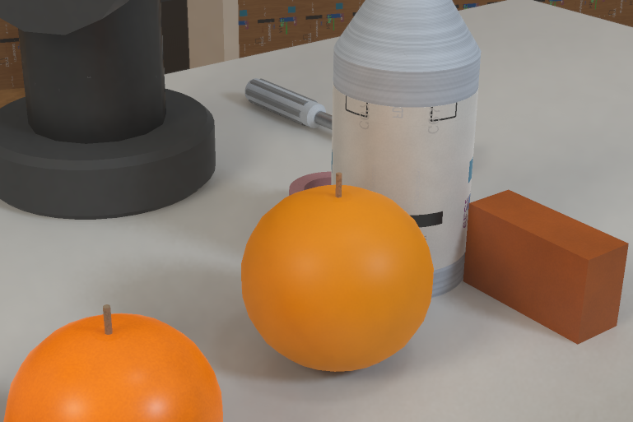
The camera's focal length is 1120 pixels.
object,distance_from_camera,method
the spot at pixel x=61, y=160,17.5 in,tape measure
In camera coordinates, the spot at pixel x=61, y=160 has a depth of 17.5 in.
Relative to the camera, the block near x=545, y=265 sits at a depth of 14.8 in.
